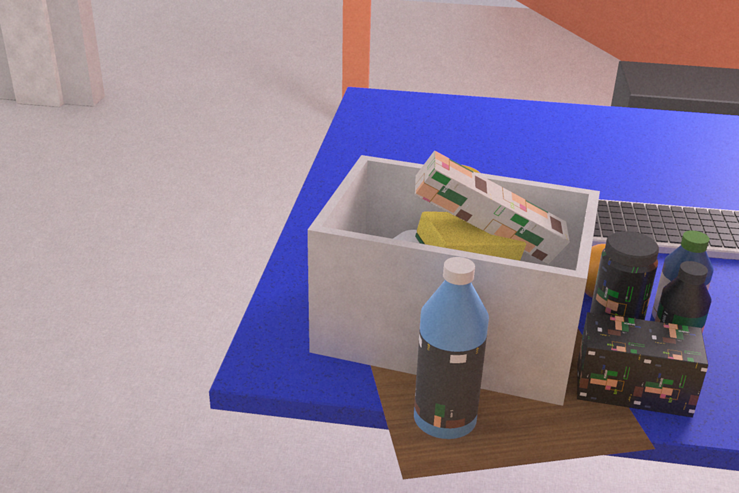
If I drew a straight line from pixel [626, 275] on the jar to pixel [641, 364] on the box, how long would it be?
Around 105 mm.
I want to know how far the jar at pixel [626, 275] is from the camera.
Around 964 mm.
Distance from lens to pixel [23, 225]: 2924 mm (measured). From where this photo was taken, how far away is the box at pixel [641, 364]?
Around 917 mm.
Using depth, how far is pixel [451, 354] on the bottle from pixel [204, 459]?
Around 1330 mm.
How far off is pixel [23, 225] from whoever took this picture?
2924 mm.
